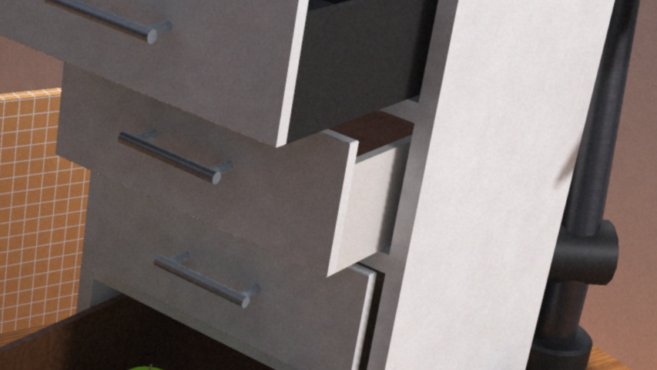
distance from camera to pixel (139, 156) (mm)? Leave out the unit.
1292
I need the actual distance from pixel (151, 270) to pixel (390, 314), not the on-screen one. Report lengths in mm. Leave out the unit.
259
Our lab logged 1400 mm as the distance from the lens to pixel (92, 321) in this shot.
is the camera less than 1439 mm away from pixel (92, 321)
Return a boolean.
True
